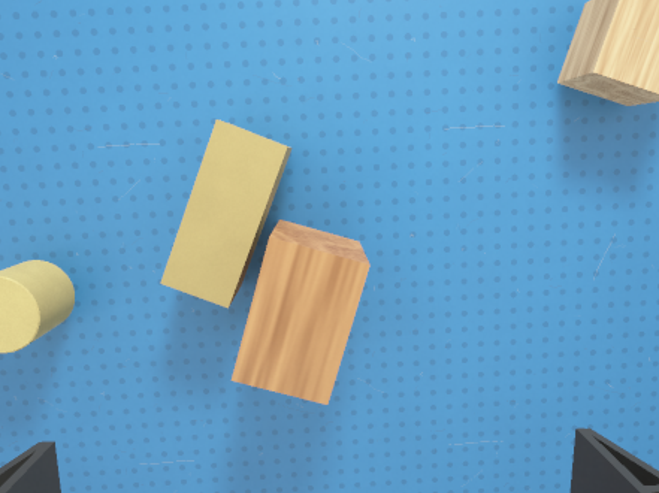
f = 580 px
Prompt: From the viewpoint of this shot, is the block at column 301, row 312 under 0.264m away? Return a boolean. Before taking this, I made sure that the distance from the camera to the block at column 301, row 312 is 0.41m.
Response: False.

